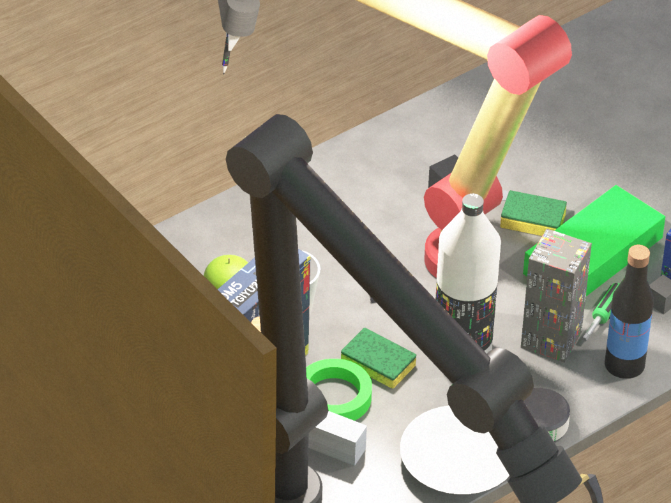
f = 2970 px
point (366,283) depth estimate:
373 centimetres.
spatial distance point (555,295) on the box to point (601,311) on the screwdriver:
15 centimetres.
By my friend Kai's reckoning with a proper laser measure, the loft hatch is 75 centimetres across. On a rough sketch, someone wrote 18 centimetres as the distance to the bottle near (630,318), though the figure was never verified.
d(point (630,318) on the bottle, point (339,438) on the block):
46 centimetres.
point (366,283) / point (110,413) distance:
57 centimetres.
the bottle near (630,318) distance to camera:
428 centimetres.
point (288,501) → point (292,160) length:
62 centimetres.
